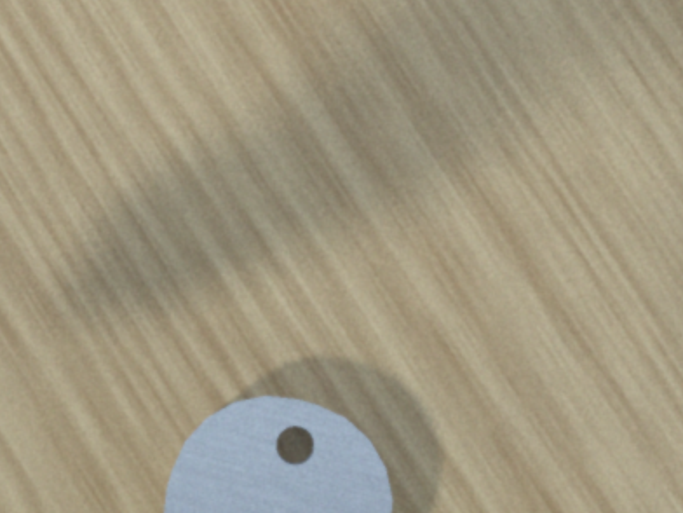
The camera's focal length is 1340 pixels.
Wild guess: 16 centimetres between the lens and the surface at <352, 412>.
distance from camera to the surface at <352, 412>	14.3 centimetres
